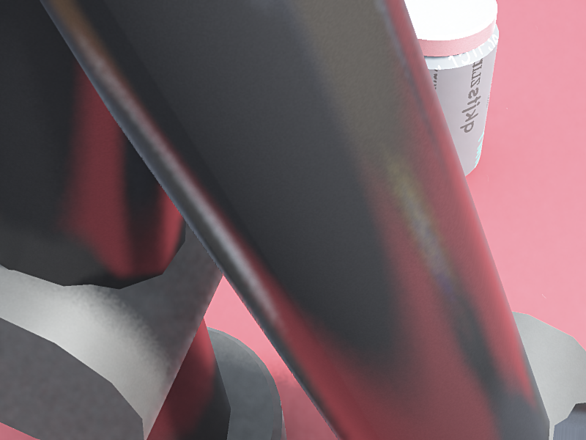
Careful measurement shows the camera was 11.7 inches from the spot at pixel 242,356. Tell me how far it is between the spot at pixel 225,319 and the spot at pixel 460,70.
6.2 inches.
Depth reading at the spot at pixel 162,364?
7.2 inches.
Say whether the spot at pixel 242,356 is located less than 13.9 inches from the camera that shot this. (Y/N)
Y.
